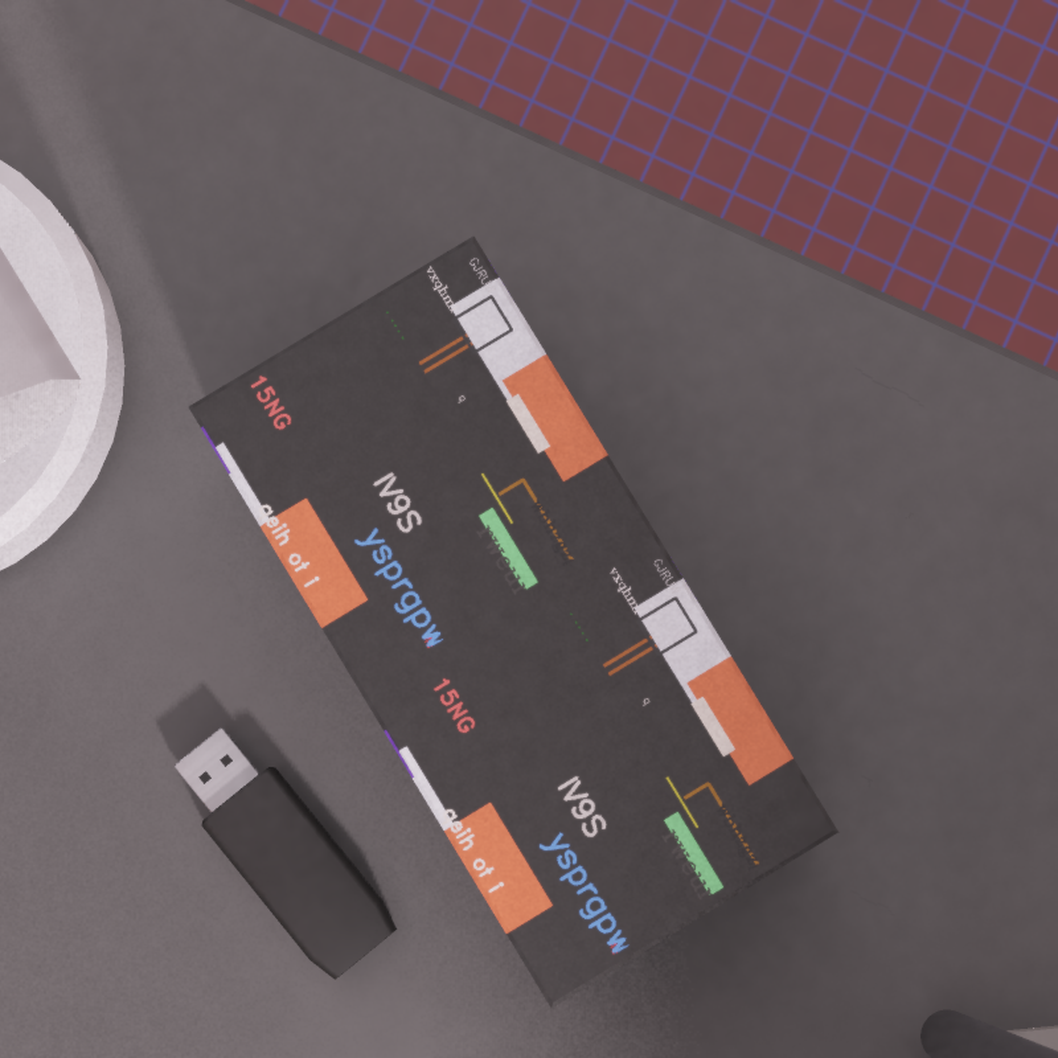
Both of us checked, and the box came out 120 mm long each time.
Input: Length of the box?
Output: 120 mm
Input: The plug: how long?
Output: 50 mm
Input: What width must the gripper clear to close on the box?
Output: 57 mm
